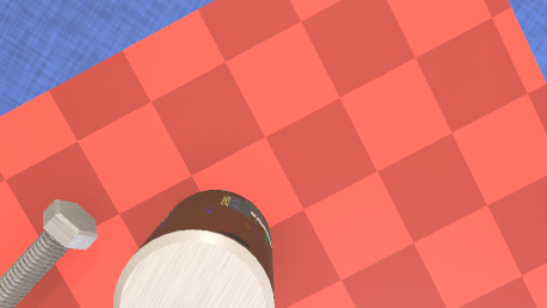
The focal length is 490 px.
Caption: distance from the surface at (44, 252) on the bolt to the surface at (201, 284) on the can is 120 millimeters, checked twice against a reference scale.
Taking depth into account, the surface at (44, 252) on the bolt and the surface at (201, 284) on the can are 120 millimeters apart.
